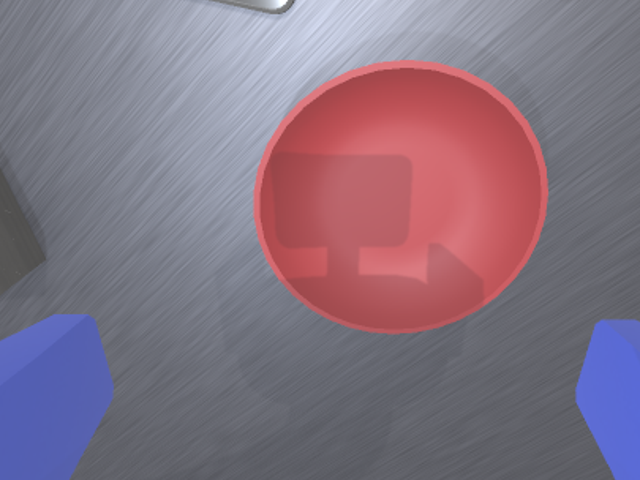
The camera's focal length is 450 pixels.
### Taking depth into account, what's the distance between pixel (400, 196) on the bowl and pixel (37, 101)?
The Euclidean distance from pixel (400, 196) on the bowl to pixel (37, 101) measures 18.3 cm.

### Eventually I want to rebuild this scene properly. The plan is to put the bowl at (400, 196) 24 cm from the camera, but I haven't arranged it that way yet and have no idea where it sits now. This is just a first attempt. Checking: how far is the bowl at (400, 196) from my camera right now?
Along the camera's viewing axis, the bowl at (400, 196) is 22.8 cm out.

